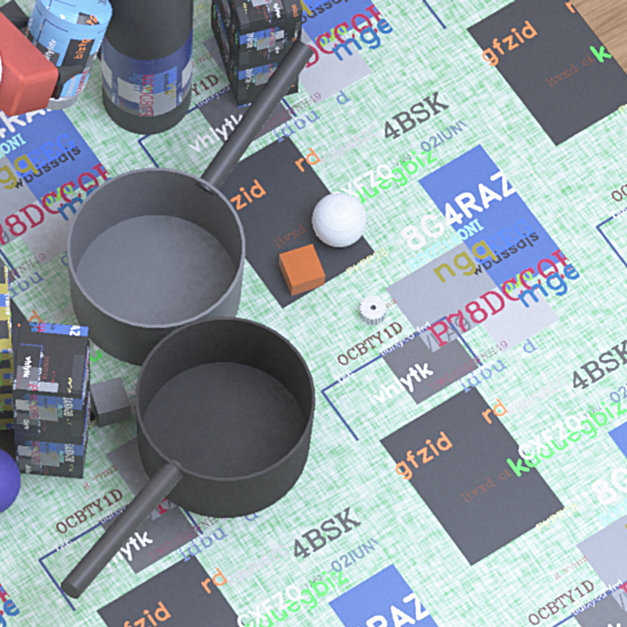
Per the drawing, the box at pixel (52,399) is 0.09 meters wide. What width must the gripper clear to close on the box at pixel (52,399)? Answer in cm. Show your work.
Physical span ≈ 9.0 cm (given)
There's nothing to calculate: the width is 9.0 cm.
